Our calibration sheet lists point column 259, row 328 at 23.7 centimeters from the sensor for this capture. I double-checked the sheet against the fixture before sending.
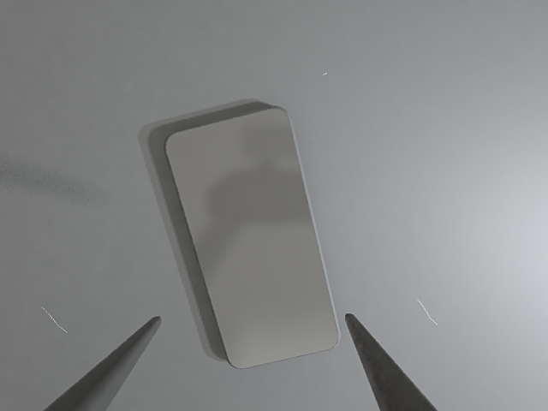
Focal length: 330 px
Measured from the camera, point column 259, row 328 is 23.7 centimeters away.
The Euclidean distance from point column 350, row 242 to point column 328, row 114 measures 9 centimeters.
